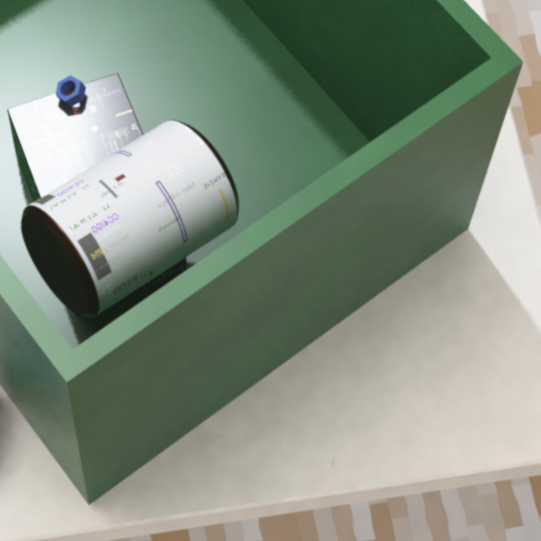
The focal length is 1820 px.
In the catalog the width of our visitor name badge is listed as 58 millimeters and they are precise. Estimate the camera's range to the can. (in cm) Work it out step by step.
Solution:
Physical span ~ 7.3 cm
Opposite edges: (97, 163), (165, 270)
Apparent span = sqrt((165 - 97)**2 + (270 - 163)**2) = 127 px
Distance = focal length * physical span / apparent span = 1820 * 7.3 / 127 = 104.6 cm
